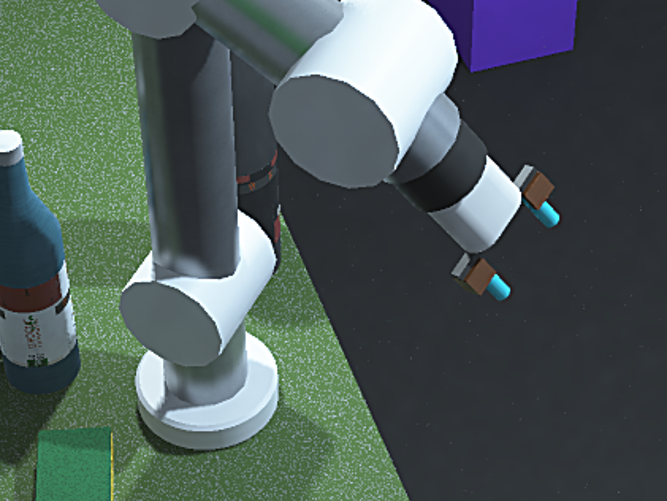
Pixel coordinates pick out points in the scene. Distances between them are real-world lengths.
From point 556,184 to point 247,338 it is 4.2 ft.
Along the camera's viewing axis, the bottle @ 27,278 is 6.1 ft out.
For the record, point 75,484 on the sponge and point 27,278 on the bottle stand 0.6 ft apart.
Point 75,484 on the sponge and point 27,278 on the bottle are 0.6 ft apart.
